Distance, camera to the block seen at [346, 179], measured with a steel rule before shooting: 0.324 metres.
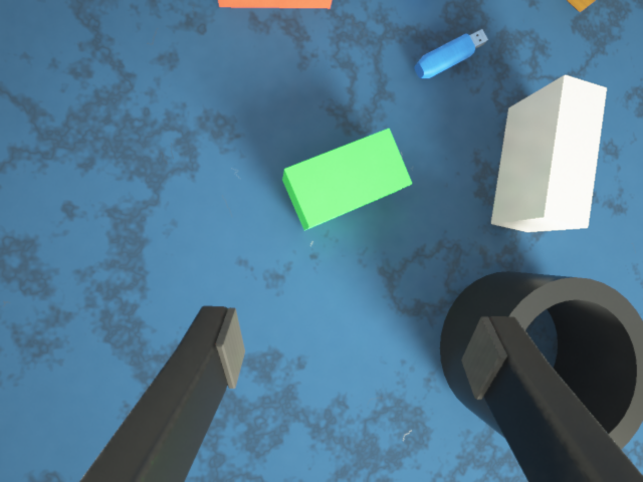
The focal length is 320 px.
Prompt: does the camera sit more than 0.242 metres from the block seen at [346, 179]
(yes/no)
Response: Yes

